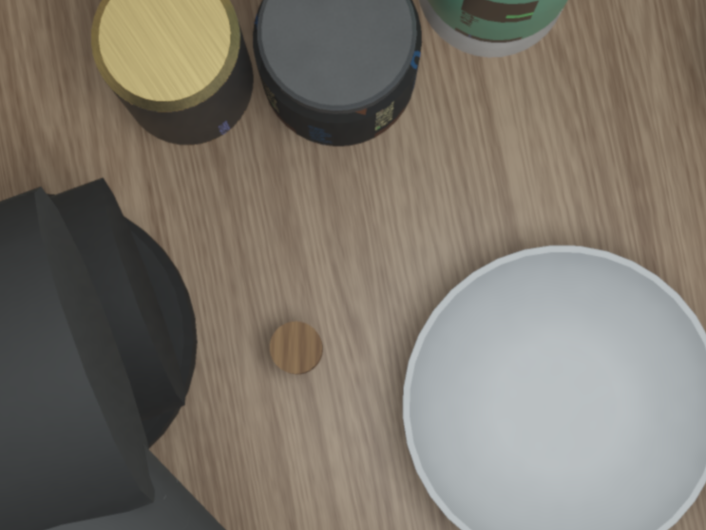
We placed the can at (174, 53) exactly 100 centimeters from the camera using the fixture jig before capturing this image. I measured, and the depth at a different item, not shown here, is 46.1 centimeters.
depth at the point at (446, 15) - 107.9 centimeters
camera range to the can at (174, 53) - 100 centimeters
